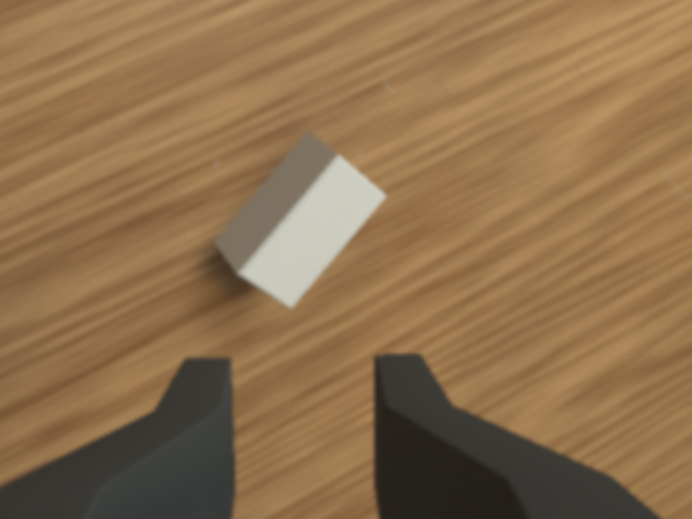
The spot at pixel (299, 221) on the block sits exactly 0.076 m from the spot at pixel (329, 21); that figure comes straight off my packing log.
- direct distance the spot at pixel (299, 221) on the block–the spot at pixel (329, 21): 0.076 m
